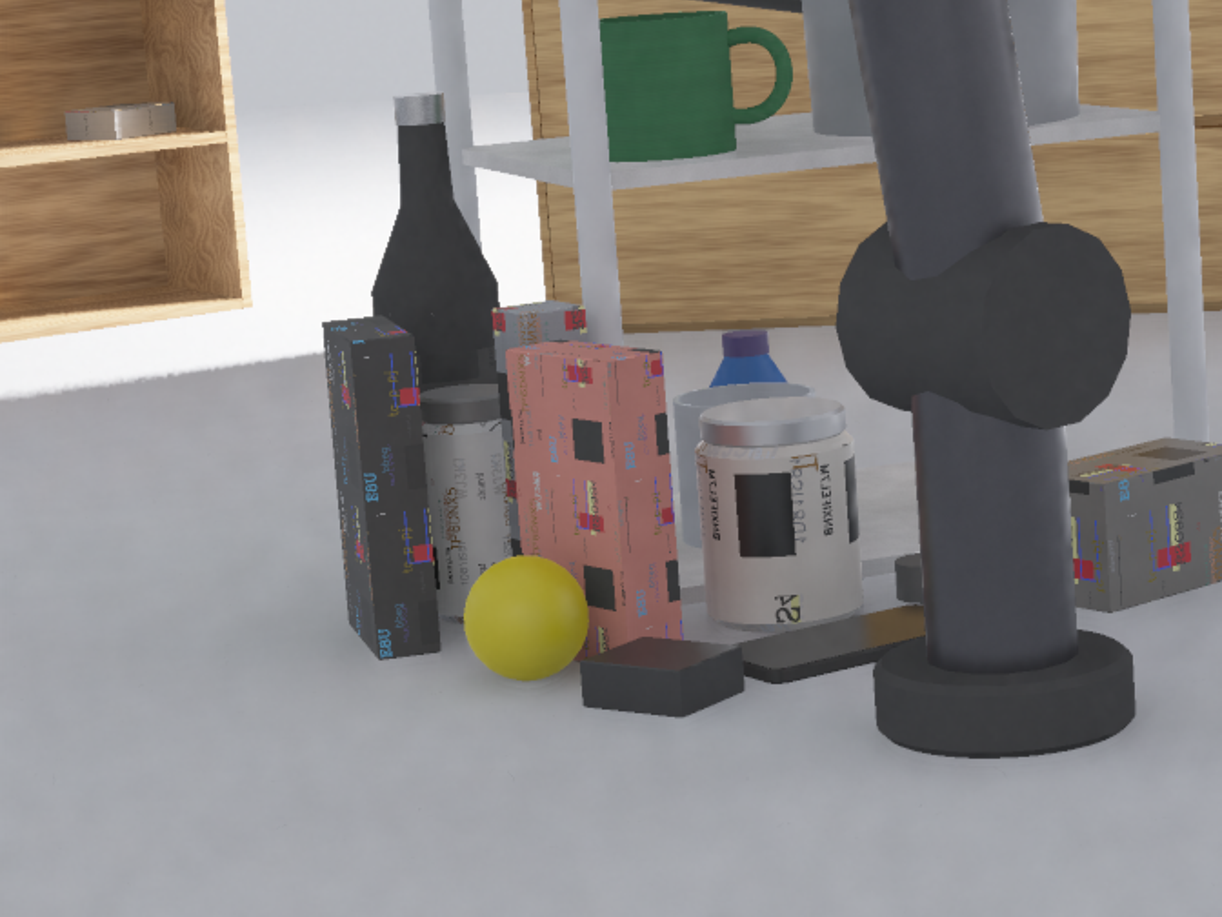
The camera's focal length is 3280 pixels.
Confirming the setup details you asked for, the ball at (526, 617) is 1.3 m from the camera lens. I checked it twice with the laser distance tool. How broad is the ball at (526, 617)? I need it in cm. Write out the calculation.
Distance from the camera = 130.0 cm (as stated)
Edge pixels: (482, 661), (570, 573)
Apparent span = sqrt((570 - 482)**2 + (661 - 573)**2) = 124 px
True span = distance from the camera * apparent span / focal length = 130.0 * 124 / 3280 = 4.9 cm
